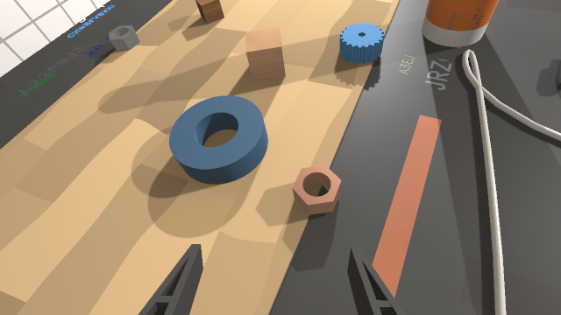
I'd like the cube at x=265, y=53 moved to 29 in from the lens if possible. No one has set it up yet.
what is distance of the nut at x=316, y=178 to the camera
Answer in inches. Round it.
roughly 7 in
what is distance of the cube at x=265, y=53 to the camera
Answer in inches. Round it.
roughly 9 in
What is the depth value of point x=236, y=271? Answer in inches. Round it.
roughly 7 in
